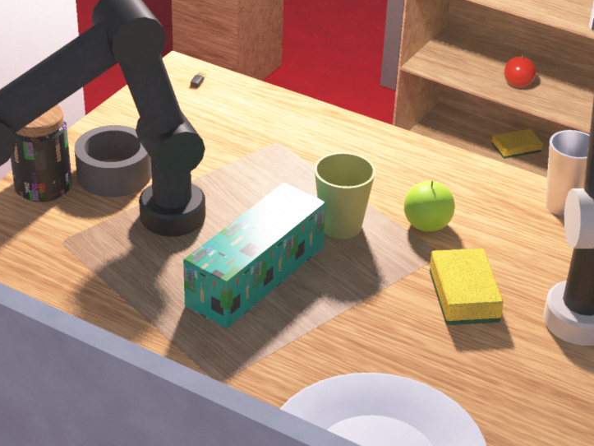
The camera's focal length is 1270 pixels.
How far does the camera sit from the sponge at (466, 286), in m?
roughly 1.53 m

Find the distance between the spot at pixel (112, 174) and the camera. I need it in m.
roughly 1.68 m

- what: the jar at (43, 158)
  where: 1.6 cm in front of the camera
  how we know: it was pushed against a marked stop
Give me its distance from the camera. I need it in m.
I think there's been a mix-up: it looks like 1.64 m, not 1.6 cm.

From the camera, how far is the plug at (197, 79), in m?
roughly 1.93 m

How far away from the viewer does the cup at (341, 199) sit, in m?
roughly 1.6 m

